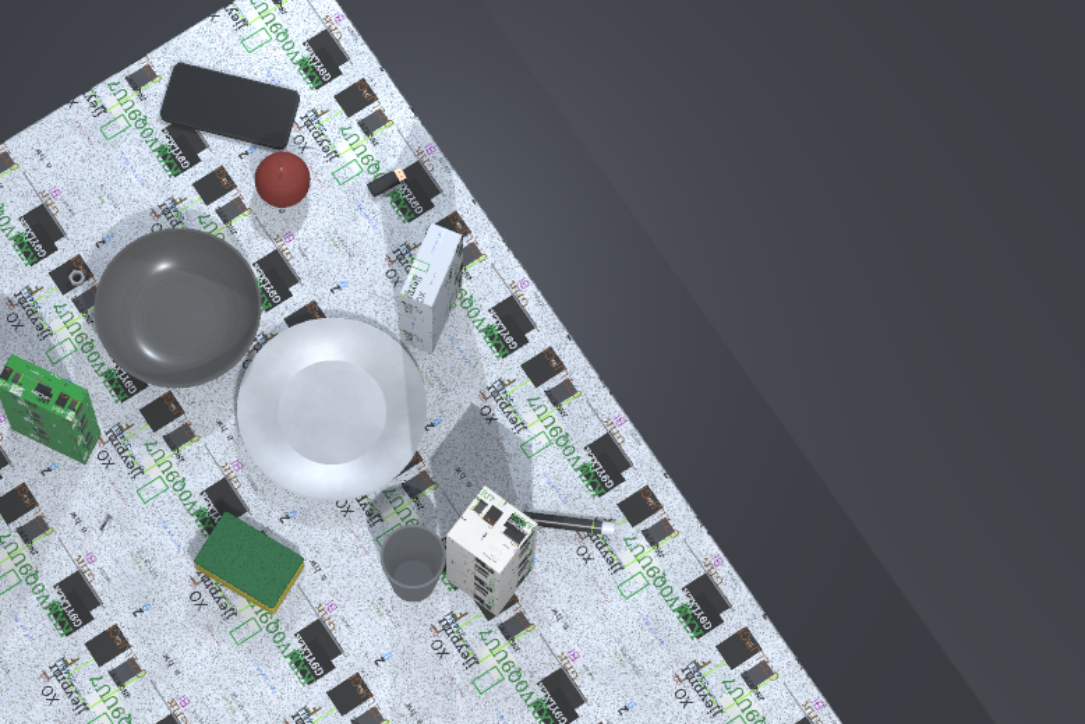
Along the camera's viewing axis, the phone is 4.57 m out.
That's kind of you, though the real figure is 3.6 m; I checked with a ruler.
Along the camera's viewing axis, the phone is 3.6 m out.
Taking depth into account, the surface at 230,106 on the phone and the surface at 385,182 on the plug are 0.16 m apart.
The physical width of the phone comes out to 0.06 m.
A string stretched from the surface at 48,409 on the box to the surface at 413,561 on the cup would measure 0.35 m.
